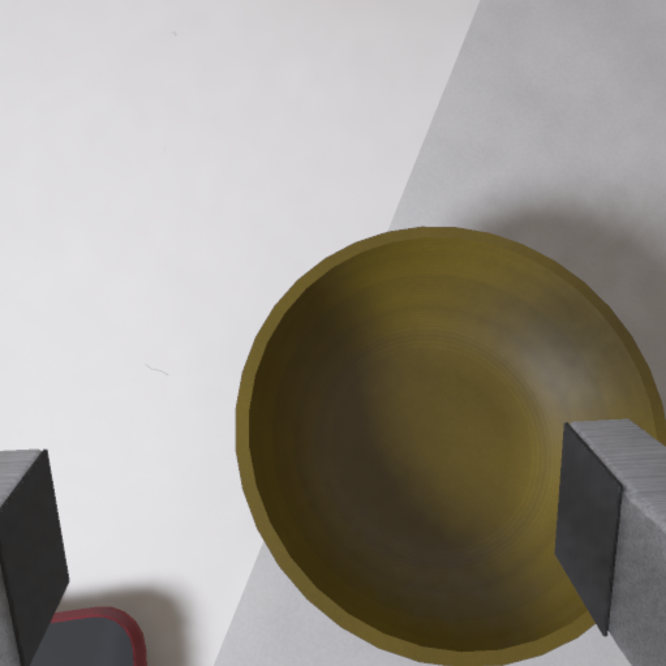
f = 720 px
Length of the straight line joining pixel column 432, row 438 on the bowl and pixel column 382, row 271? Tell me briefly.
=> I get 44 millimeters.
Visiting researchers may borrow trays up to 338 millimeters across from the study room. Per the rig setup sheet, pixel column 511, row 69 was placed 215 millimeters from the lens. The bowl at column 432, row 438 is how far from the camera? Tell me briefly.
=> That's 171 millimeters.
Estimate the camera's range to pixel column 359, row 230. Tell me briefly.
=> It's 192 millimeters away.
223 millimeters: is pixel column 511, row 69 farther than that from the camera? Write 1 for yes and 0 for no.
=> 0
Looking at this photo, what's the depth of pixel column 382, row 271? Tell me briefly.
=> 167 millimeters.
